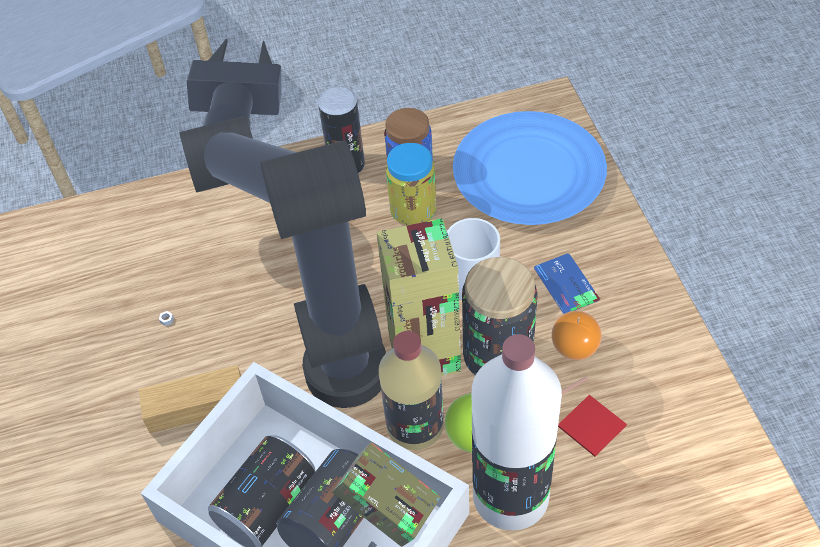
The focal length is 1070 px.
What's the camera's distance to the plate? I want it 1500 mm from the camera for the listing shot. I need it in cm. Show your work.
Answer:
Real span ≈ 21.5 cm
Endpoints: (453, 168), (606, 168)
Span in the image = 606 − 453 = 153 px
Distance from the camera = focal length × real span ÷ span in the image = 1070 × 21.5 ÷ 153 = 150.4 cm
